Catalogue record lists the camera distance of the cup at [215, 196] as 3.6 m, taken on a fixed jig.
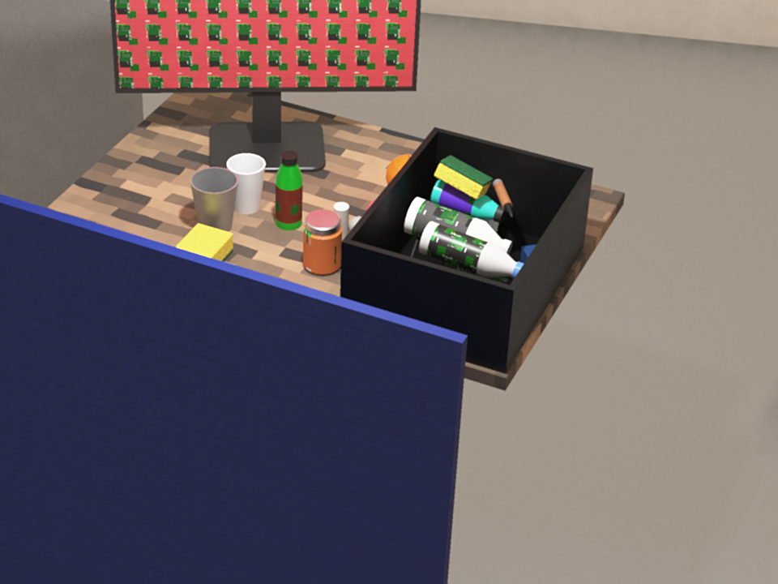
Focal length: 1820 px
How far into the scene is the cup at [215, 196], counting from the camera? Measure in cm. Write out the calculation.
Depth = 360.0 cm (from the question)
There's nothing to calculate: the depth is 360.0 cm.
